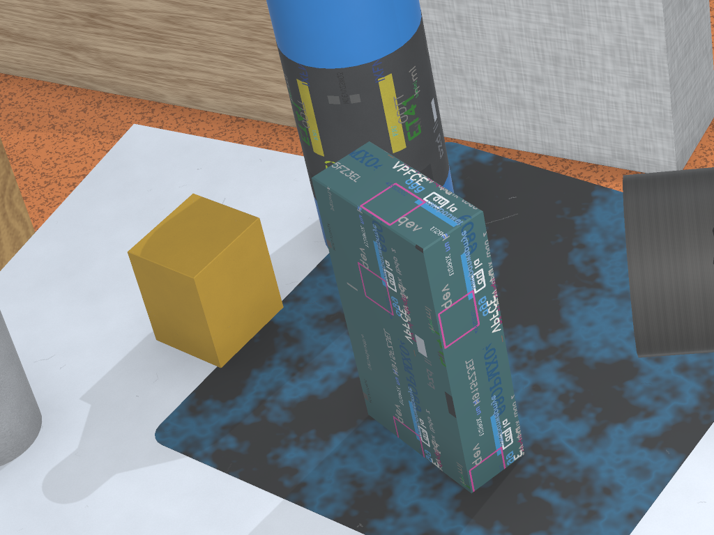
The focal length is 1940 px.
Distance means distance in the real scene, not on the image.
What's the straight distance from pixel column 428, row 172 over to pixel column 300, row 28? 135 millimeters
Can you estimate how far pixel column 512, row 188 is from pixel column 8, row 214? 460 millimeters
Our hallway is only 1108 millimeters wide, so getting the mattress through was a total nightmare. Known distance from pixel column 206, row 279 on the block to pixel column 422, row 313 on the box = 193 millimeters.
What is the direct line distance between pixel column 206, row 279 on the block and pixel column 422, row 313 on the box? 193 millimeters
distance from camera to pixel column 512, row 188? 1256 millimeters
